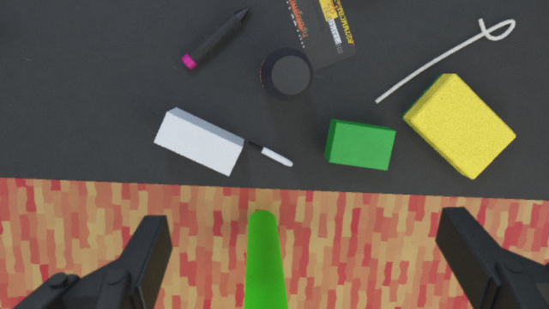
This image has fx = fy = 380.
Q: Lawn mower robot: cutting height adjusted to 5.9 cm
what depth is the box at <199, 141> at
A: That's 39.2 cm.
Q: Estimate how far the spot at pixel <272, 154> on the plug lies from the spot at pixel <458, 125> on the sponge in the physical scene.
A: It's about 20.7 cm.
